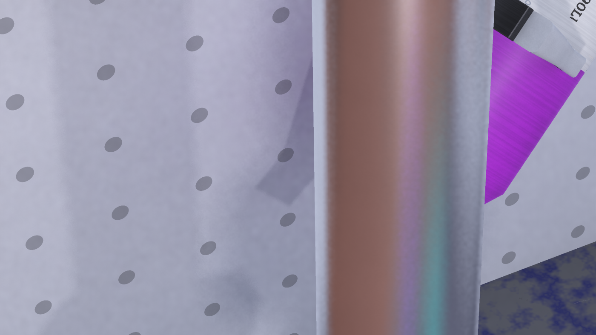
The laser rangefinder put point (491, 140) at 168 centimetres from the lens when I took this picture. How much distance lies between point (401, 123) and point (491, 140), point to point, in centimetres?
A straight line from point (401, 123) to point (491, 140) would be 49.8 centimetres long.
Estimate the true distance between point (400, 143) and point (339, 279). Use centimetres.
Going straight from point (400, 143) to point (339, 279) covers 11.7 centimetres.
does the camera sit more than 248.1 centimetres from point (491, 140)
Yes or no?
No
